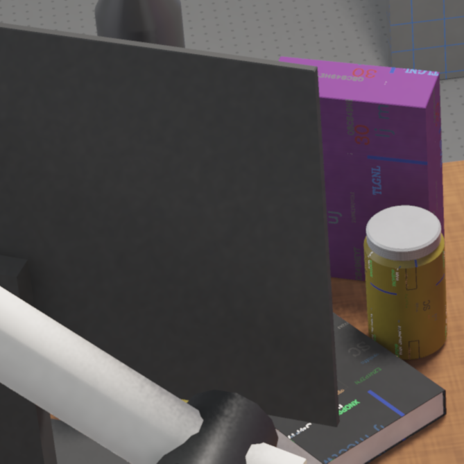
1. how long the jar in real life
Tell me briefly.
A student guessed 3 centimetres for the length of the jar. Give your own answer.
About 15 centimetres.
